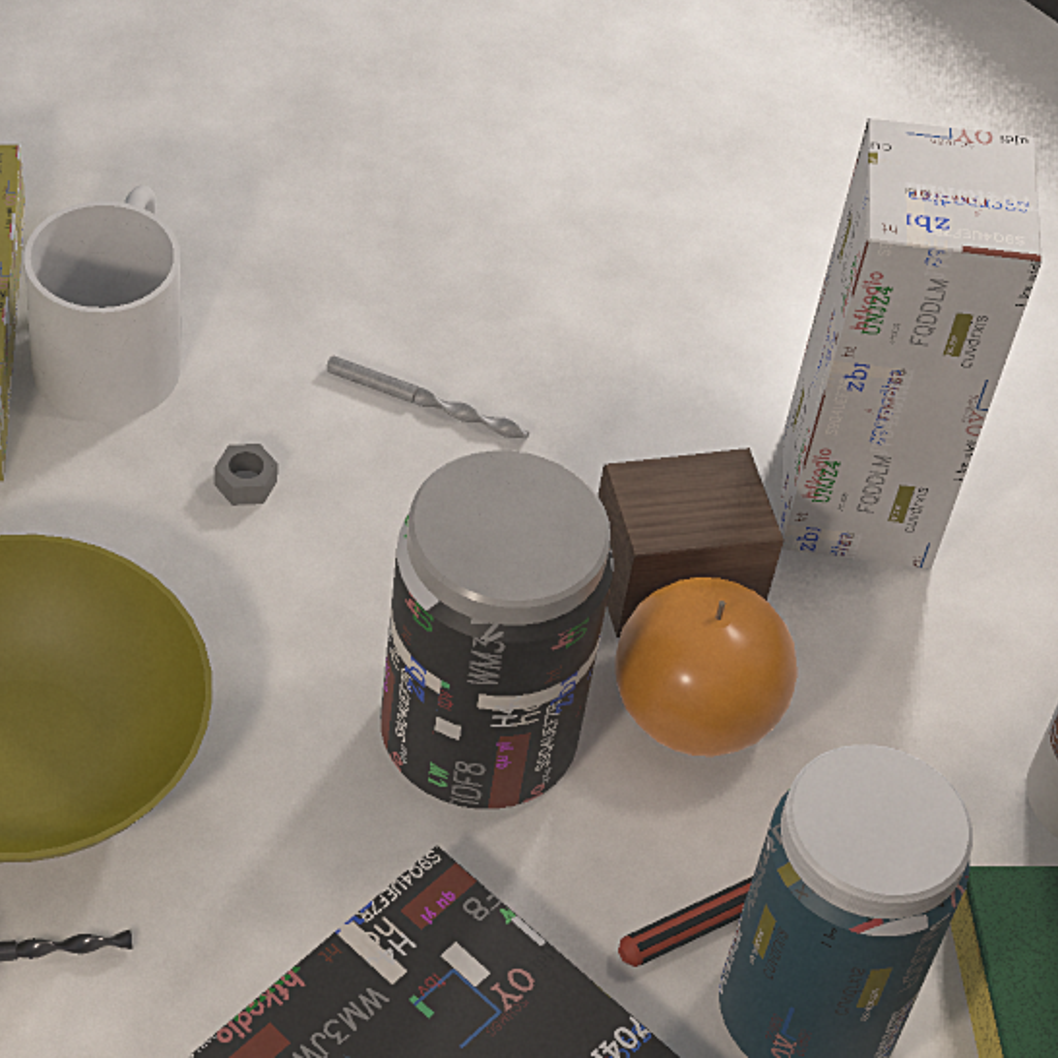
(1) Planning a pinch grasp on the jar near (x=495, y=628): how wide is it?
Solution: ~8.2 centimeters.
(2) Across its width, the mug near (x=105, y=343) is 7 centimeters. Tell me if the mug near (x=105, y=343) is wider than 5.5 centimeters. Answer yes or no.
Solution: Yes.
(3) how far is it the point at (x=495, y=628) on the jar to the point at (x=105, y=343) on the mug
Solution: ~27.7 centimeters.
